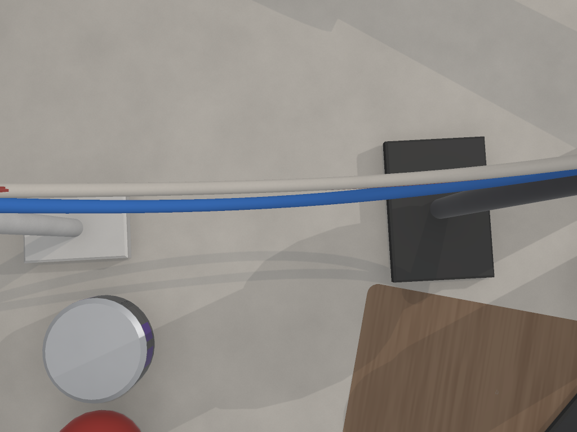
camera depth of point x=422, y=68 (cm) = 50
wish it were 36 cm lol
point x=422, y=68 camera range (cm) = 50
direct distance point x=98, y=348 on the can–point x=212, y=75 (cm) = 25
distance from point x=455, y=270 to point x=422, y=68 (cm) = 18
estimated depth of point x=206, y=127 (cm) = 49
